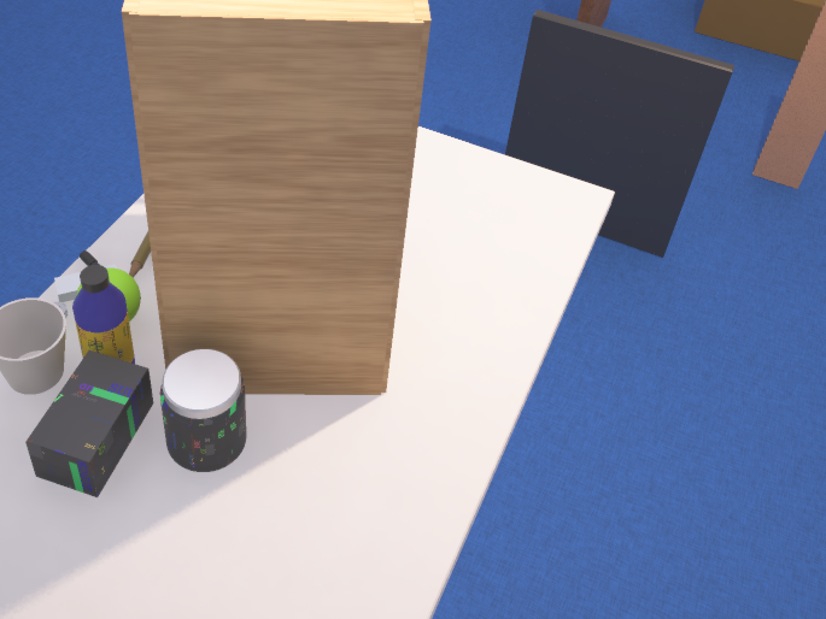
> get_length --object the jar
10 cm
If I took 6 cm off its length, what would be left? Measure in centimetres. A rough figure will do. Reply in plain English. Going by the figure you gave, it's 4 cm.
